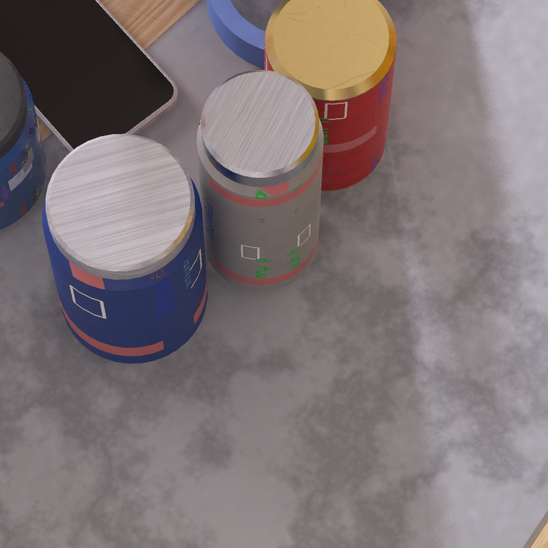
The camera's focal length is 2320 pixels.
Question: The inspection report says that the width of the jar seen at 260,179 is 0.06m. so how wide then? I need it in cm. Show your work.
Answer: Real size ~ 6.0 cm (given)
No estimate is needed, so the answer is 6.0 cm.
